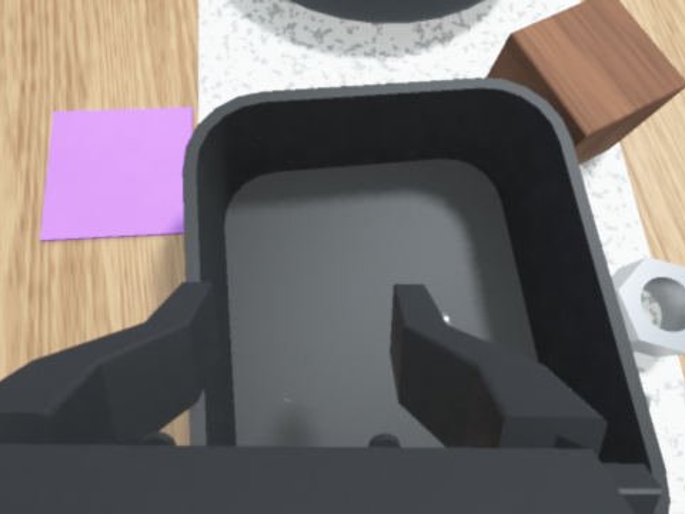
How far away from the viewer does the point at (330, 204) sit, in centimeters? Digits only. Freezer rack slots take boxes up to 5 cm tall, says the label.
22.6

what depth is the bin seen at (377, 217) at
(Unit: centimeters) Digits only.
22.6

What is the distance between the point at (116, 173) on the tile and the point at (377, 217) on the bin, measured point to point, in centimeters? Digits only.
12.8

